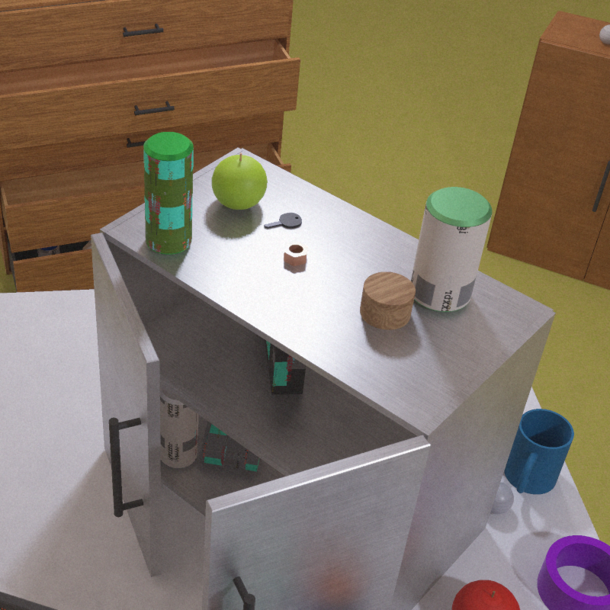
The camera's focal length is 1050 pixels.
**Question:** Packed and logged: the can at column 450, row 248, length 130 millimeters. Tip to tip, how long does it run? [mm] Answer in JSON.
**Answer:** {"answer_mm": 130}

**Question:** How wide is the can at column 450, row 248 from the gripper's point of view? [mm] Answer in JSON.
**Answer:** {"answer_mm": 64}

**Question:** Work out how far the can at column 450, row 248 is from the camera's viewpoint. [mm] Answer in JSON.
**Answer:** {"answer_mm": 1042}

